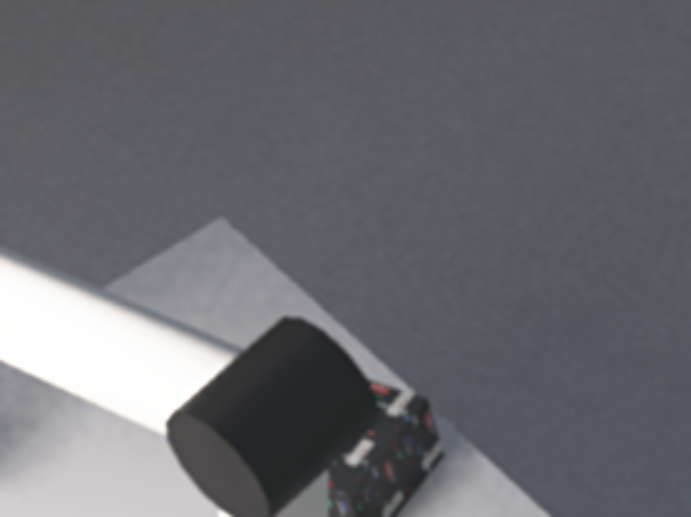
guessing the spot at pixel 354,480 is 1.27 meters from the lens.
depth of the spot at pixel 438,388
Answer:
It's about 3.86 meters away.
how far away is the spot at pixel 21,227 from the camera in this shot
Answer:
4.27 meters from the camera.
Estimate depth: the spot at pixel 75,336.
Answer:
Its depth is about 2.2 meters.
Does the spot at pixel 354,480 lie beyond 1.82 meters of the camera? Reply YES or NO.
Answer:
YES
